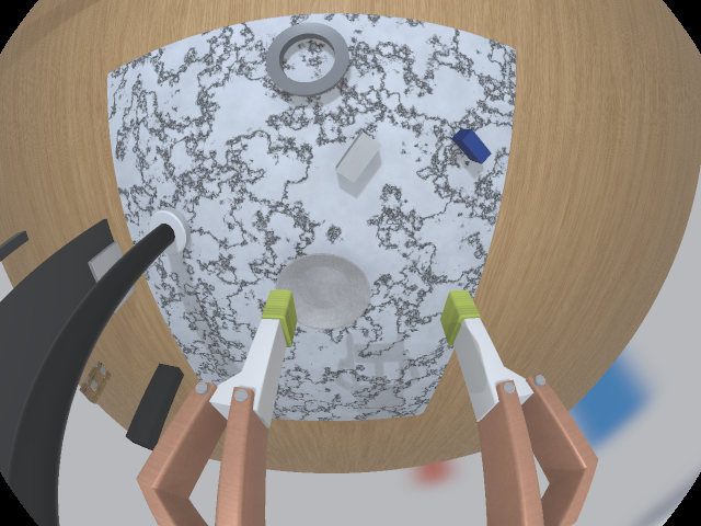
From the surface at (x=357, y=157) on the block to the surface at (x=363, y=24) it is 21.1 centimetres.
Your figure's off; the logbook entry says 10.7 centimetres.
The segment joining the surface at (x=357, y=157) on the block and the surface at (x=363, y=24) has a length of 10.7 centimetres.
